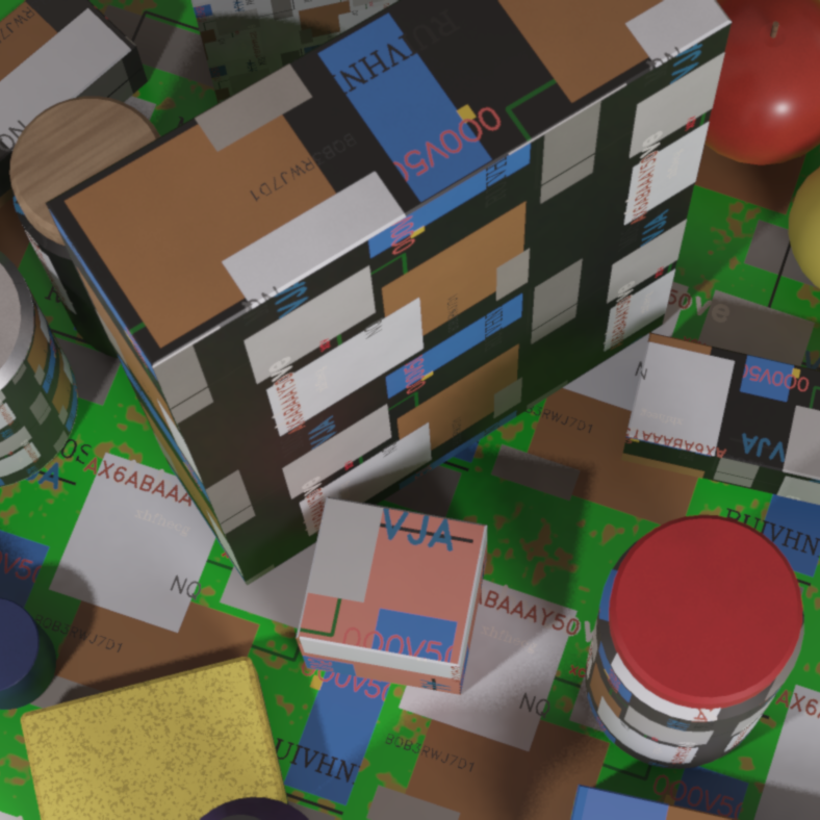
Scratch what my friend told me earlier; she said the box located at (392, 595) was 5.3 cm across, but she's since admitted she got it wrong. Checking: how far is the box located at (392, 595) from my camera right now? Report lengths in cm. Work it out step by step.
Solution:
Actual span ≈ 6.6 cm
Edges: (308, 580), (476, 610)
Span in pixels = sqrt((476 - 308)^2 + (610 - 580)^2) = 171 px
Focal length ≈ 2340 px
Depth = focal length * actual span / span in pixels = 2340 * 6.6 / 171 = 90.3 cm
